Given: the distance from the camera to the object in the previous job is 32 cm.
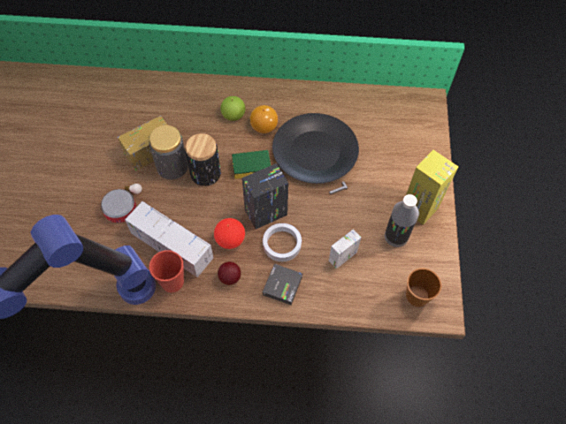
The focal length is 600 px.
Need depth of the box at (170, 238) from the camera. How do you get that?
Physical span ≈ 22.3 cm
Edges: (131, 213), (207, 263)
Span in the image = √((207 - 131)² + (263 - 213)²) = 91 px
Distance = focal length · physical span / span in the image = 600 · 22.3 / 91 = 147.0 cm
